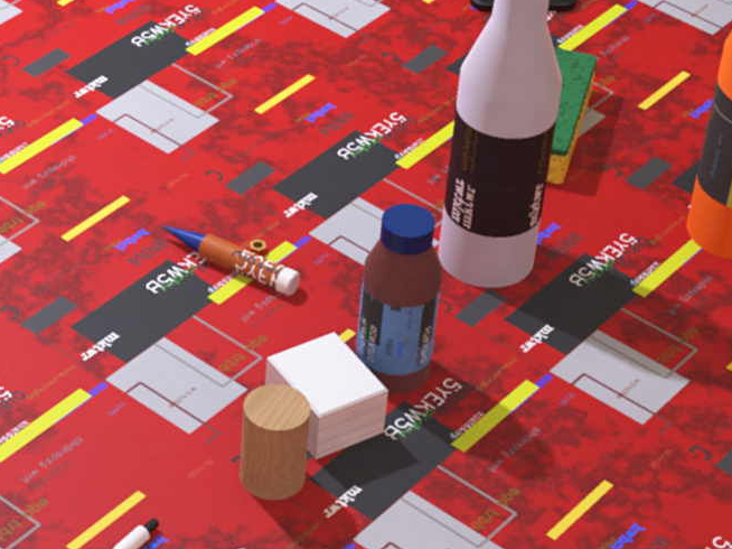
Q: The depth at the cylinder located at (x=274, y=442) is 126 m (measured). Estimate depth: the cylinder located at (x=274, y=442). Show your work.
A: 126 m can't be right, so I'll go by the picture.
Real size ≈ 3.5 cm
Edge pixels: (242, 440), (307, 443)
Size in pixels = √((307 − 242)² + (443 − 440)²) = 65 px
Focal length ≈ 2300 px
Depth = focal length × real size / size in pixels = 2300 × 3.5 / 65 = 123.8 cm
